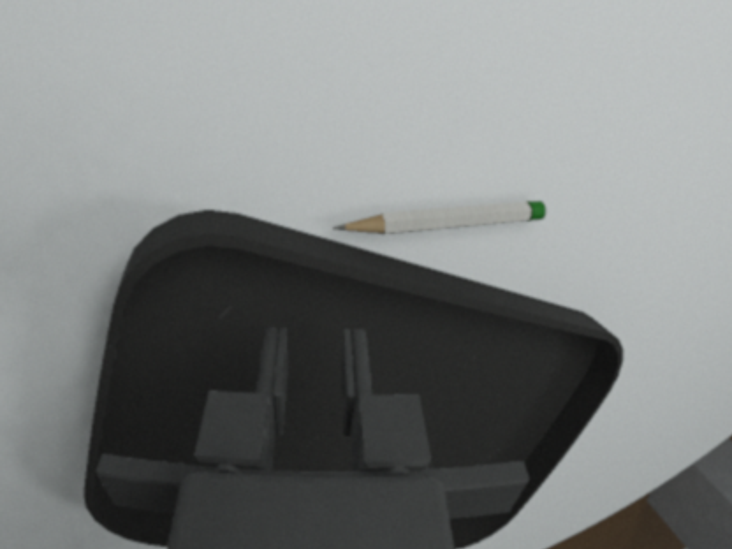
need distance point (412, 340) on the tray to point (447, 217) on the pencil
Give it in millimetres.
It's about 54 millimeters.
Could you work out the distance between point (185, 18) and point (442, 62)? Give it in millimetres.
I'd say 84 millimeters.
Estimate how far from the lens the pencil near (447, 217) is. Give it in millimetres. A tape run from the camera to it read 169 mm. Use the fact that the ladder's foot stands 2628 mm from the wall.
It's 169 millimeters.
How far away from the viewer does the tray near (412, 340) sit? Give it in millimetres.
195 millimeters.
